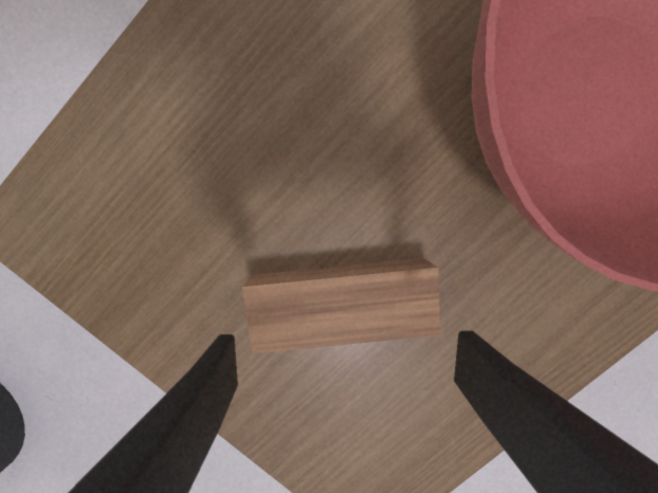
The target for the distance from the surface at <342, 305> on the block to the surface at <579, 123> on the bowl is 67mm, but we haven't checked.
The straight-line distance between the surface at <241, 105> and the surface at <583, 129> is 188mm.
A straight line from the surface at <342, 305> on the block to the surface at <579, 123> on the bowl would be 164mm long.
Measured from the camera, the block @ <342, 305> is 161mm away.
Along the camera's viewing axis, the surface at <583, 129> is 165mm out.
